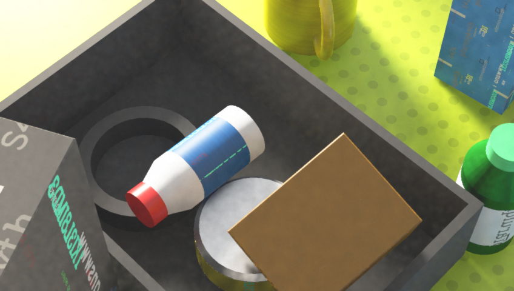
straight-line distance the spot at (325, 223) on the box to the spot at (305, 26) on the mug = 9.8 in
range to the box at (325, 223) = 22.3 in
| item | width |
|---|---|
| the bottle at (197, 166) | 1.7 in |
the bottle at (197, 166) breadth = 1.7 in
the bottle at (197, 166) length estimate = 4.3 in
